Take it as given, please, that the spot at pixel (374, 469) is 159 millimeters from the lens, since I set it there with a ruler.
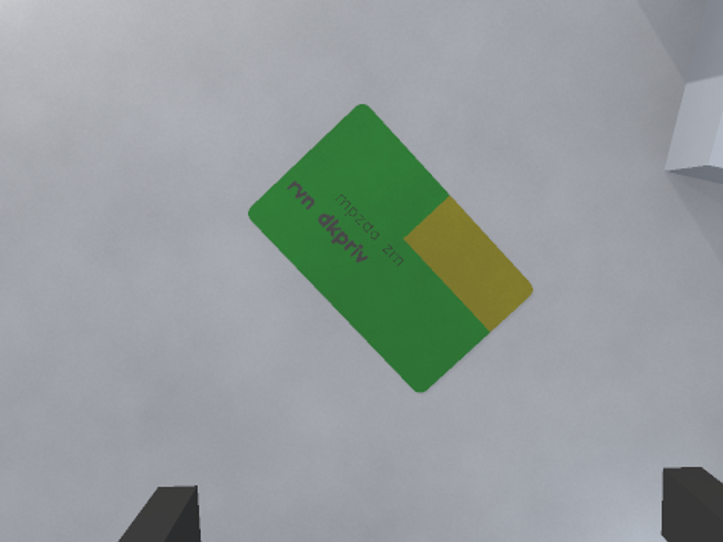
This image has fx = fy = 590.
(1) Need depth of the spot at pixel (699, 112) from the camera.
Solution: 139 millimeters
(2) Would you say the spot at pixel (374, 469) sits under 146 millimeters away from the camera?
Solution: Nope
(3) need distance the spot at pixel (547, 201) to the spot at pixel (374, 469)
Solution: 84 millimeters
